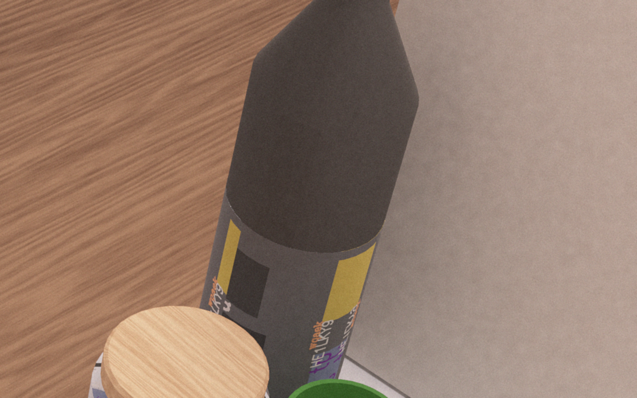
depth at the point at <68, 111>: 247.6 cm
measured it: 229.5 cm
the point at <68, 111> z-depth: 229.5 cm
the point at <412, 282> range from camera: 94.1 cm
